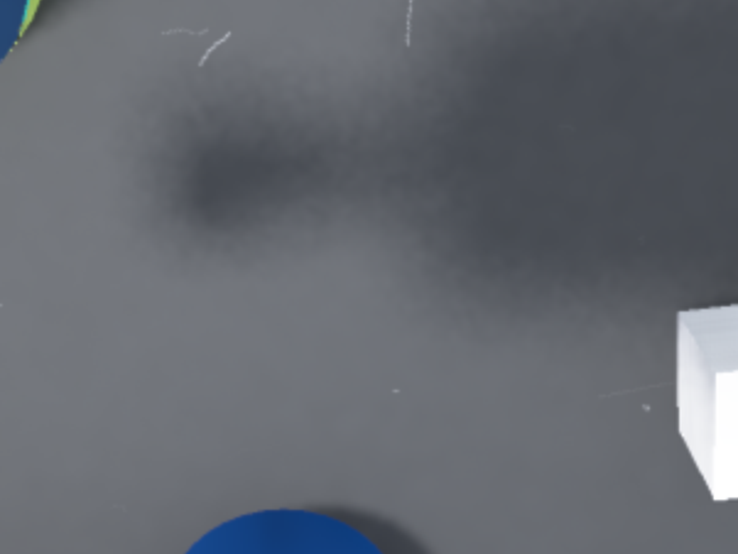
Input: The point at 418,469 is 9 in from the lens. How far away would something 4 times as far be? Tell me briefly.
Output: It works out to 36 in.
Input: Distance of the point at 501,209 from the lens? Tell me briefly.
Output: The depth is 8 in.
